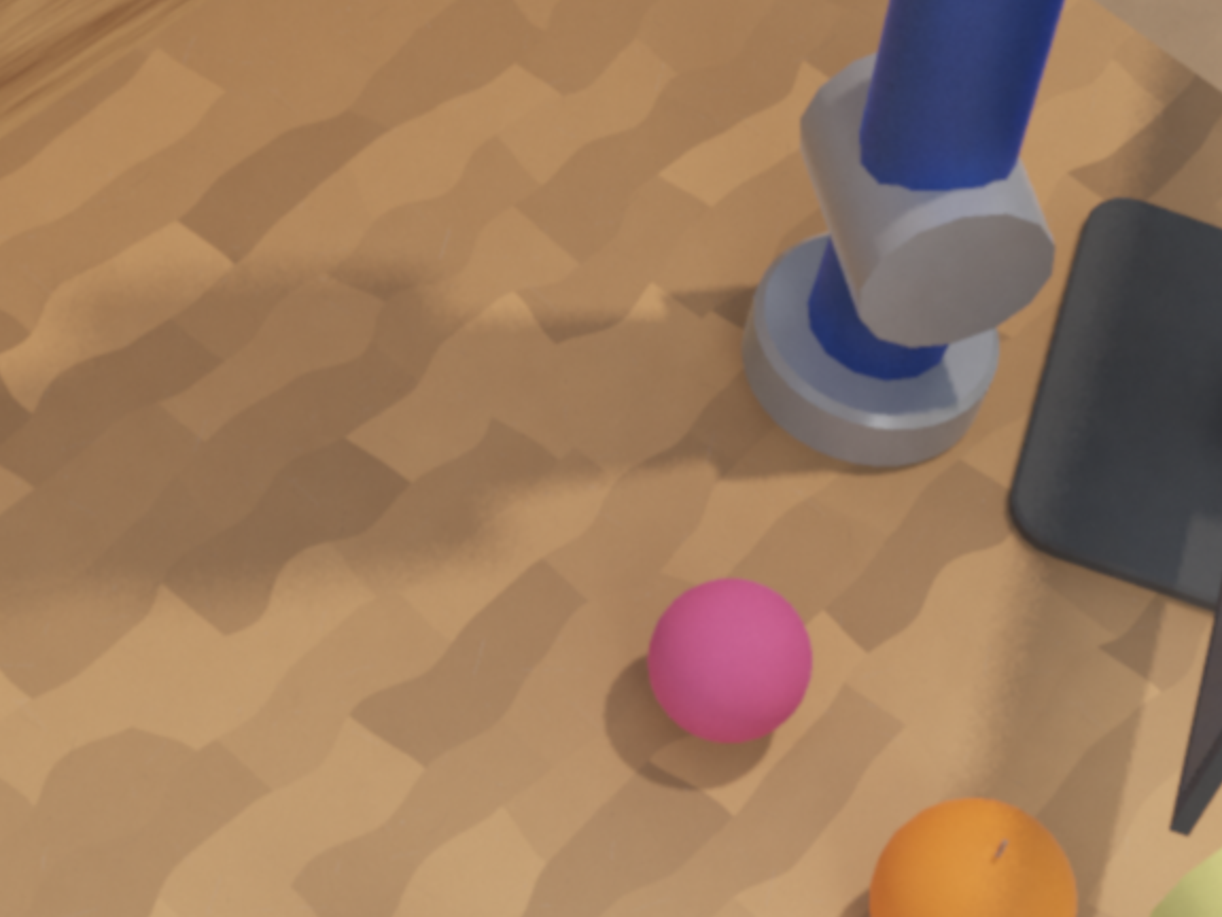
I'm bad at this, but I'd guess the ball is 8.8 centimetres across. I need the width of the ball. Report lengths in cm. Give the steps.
Distance from the camera: about 118.1 cm
Endpoints: (648, 660), (811, 660)
Apparent size = 811 - 648 = 163 px
Focal length: about 2970 px
True size = distance from the camera * apparent size / focal length = 118.1 * 163 / 2970 = 6.5 cm
